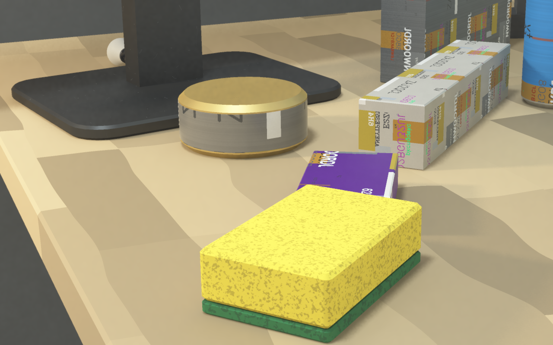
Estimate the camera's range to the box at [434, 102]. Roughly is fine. 64cm, roughly.
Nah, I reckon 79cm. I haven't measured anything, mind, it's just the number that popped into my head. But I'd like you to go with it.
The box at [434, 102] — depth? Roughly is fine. Approximately 64cm.
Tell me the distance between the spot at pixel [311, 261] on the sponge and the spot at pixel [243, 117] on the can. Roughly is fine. It comes to 24cm.
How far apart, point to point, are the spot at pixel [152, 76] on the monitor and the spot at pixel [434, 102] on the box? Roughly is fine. roughly 26cm
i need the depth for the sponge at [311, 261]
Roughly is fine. About 44cm.
